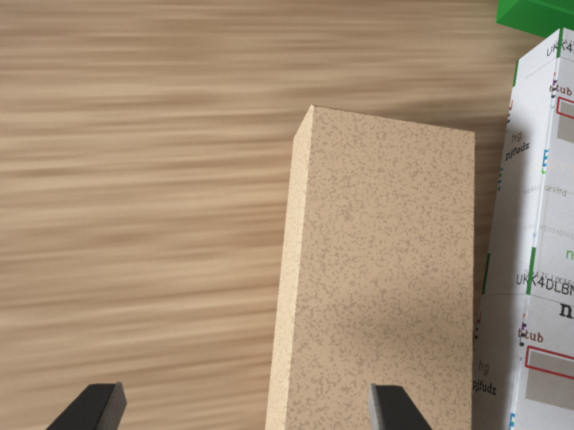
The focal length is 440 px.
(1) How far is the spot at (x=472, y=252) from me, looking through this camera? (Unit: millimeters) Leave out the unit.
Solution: 150
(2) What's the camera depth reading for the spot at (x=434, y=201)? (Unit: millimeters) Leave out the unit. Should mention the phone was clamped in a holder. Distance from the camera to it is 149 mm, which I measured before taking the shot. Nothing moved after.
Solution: 149
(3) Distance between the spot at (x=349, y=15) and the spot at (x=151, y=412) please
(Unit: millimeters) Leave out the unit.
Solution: 179
